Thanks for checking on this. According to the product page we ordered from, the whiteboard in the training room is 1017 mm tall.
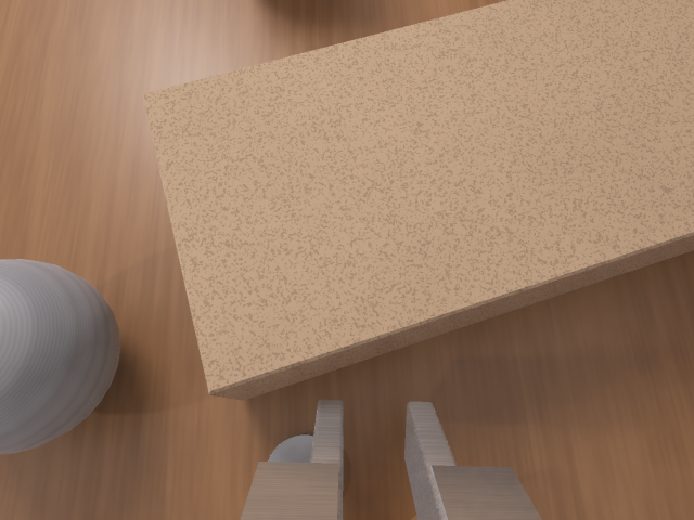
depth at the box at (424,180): 140 mm.
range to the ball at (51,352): 121 mm.
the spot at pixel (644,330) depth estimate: 170 mm.
